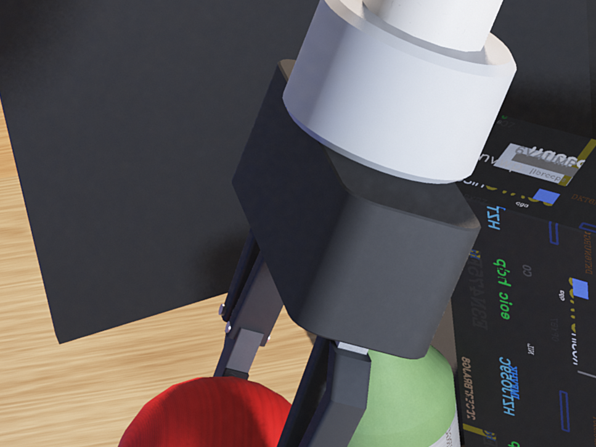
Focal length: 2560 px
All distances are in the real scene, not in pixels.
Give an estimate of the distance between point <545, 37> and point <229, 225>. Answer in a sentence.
The distance from point <545, 37> to point <229, 225> is 182 millimetres.
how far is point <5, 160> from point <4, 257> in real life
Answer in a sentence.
A straight line from point <4, 257> to point <5, 160> would be 1531 millimetres long.
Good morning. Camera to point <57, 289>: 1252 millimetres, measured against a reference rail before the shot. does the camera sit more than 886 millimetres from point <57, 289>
yes
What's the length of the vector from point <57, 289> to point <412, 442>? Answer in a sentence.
The Euclidean distance from point <57, 289> to point <412, 442> measures 208 millimetres.
